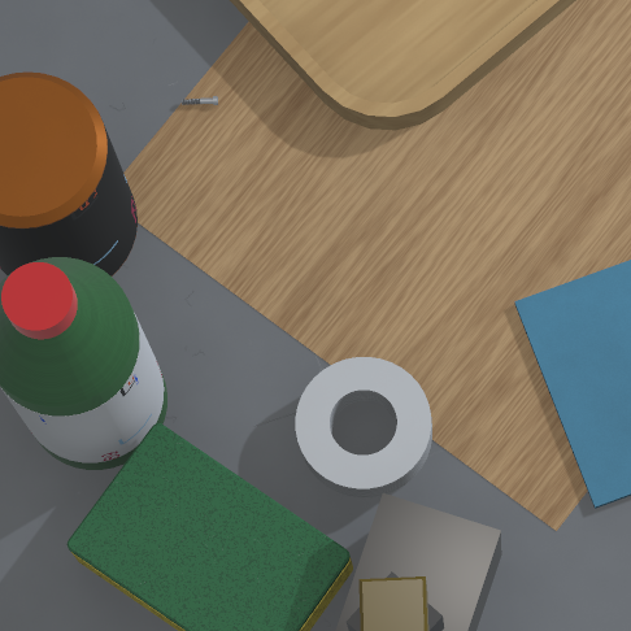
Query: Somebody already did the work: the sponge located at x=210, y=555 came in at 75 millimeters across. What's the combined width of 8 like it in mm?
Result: 600 mm
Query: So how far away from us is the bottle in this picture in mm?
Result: 1165 mm
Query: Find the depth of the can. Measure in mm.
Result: 1211 mm
